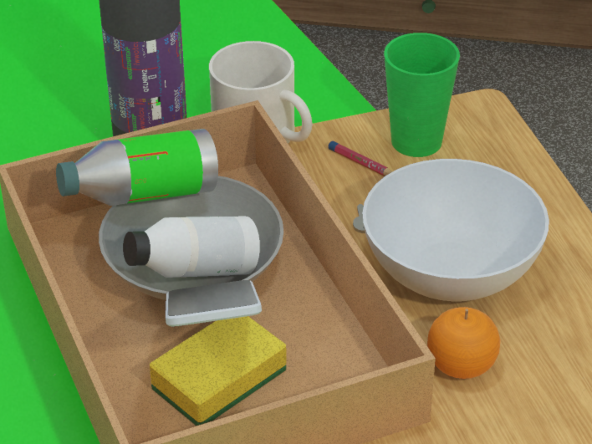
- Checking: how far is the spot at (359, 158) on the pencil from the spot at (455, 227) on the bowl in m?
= 0.14
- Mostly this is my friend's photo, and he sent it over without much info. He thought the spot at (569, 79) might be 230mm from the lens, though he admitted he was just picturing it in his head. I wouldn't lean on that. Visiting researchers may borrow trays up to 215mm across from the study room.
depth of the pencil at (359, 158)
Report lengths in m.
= 1.53
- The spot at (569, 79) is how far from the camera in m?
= 3.04
